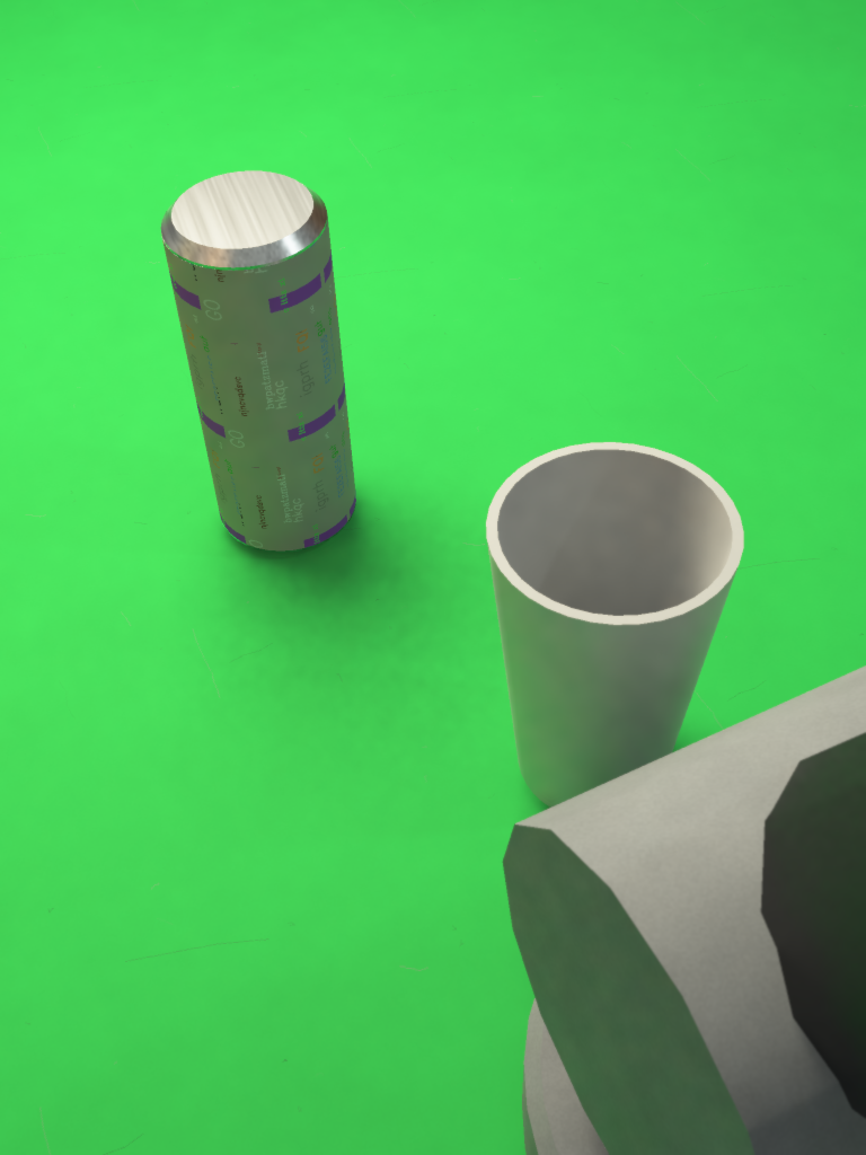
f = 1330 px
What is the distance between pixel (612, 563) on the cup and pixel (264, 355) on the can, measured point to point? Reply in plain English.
Around 131 mm, point to point.
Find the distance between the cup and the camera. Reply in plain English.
Close to 408 mm.
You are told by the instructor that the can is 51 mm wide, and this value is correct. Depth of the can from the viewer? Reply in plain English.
428 mm.
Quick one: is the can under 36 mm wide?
no
